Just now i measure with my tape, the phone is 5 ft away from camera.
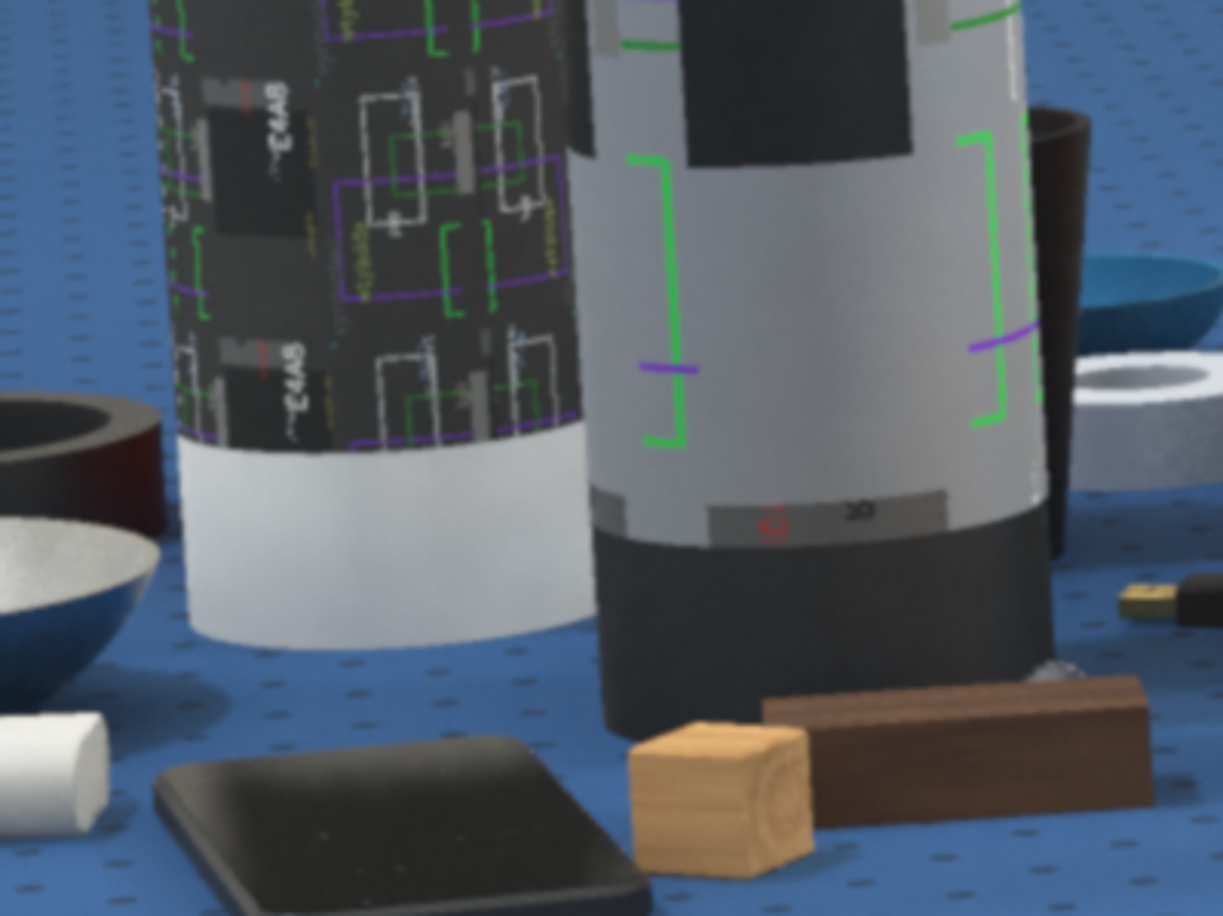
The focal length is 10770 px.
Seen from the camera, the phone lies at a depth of 5 ft.
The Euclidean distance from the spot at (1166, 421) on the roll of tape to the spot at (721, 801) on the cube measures 1 ft.
